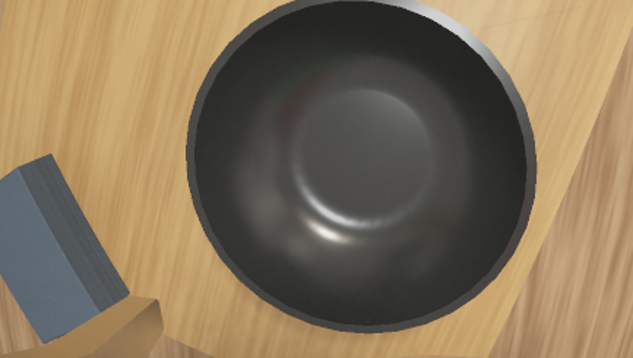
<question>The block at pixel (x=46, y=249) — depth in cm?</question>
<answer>21.5 centimeters</answer>
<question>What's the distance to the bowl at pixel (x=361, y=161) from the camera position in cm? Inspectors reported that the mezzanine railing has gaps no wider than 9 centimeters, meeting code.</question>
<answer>19.8 centimeters</answer>
